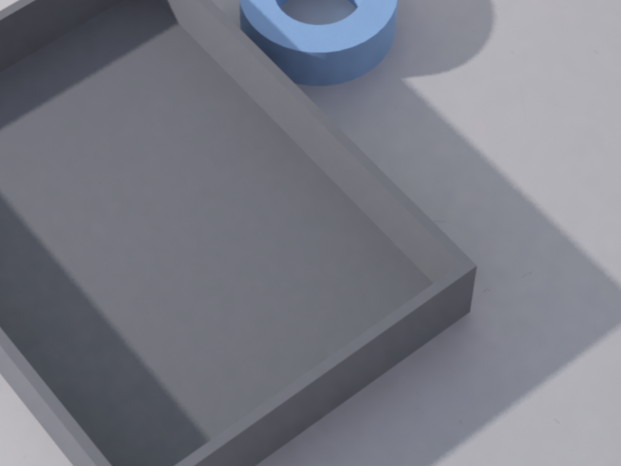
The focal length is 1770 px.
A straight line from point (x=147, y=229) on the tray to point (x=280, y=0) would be 10.9cm long.
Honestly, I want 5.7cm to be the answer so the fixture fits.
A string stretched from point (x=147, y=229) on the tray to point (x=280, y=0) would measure 10.9cm.
